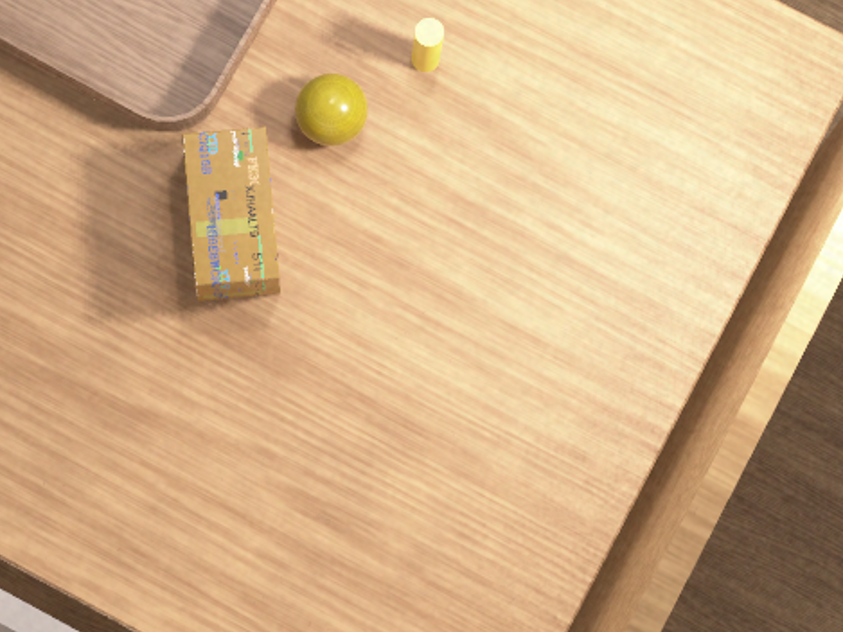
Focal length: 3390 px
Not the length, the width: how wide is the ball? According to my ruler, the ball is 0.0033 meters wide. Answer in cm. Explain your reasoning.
0.0033 meters can't be right, so I'll go by the picture.
Distance ≈ 262.0 cm
Opposite edges: (295, 109), (367, 109)
Size in pixels = 367 - 295 = 72 px
Real size = distance × size in pixels / focal length = 262.0 × 72 / 3390 = 5.6 cm
